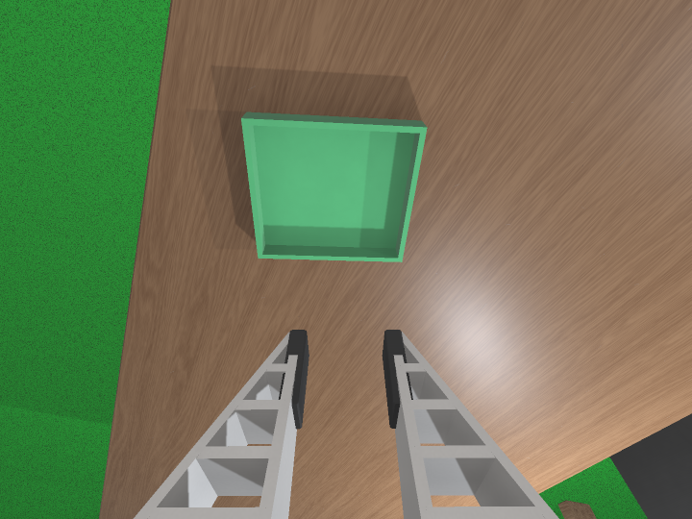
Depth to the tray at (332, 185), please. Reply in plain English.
The tray at (332, 185) sits about 349 millimeters away.
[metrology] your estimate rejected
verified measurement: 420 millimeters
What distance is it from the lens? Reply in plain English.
According to the information above, 420 millimeters.
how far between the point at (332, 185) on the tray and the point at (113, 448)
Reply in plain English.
I get 832 millimeters.
